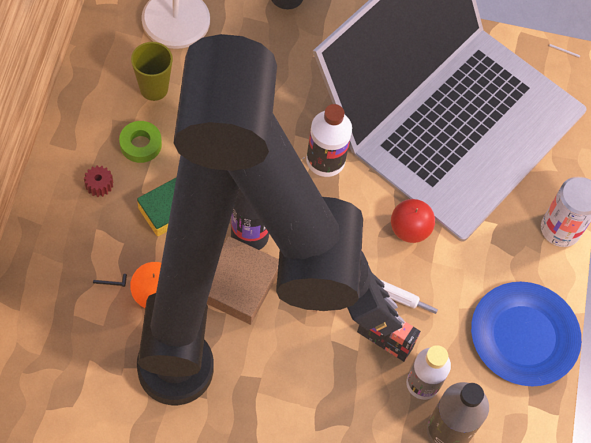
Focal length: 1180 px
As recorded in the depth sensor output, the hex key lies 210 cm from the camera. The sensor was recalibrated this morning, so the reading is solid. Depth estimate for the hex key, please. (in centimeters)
210 cm
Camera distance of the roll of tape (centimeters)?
~220 cm
